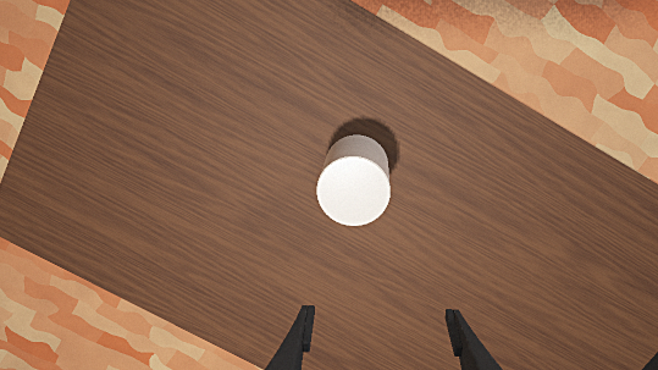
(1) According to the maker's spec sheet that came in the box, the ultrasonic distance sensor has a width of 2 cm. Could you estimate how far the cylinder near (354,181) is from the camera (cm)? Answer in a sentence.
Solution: The depth is 42.1 cm.
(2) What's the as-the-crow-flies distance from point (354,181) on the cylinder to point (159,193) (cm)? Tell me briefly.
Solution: 21.1 cm
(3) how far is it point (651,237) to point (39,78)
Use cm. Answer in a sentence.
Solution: The distance is about 59.2 cm.
